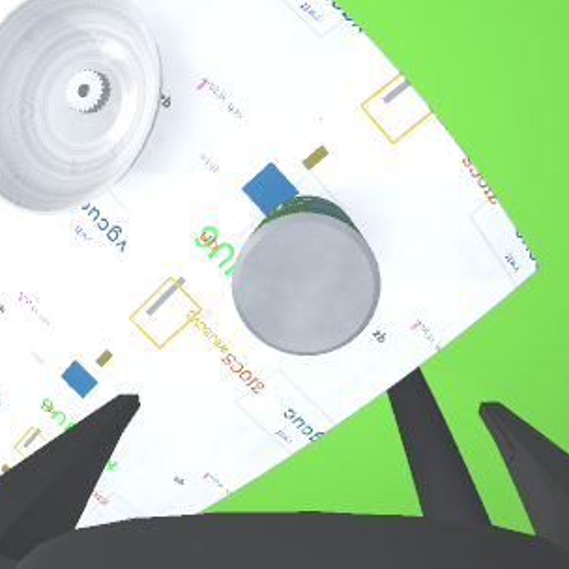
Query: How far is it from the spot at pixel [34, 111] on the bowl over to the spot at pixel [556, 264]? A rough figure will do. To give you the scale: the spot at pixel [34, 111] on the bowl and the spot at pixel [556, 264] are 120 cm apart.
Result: 120 cm.
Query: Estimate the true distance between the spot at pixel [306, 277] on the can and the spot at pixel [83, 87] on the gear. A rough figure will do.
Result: About 23 cm.
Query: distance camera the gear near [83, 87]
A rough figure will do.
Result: About 27 cm.
